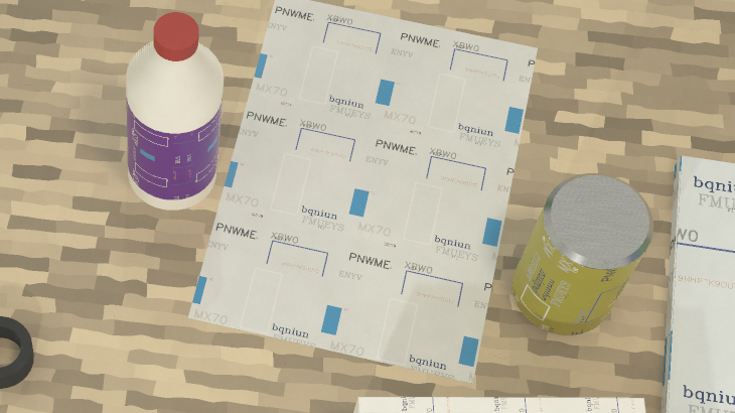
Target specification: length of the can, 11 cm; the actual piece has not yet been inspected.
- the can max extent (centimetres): 12.2
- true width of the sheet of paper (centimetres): 21
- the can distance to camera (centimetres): 109
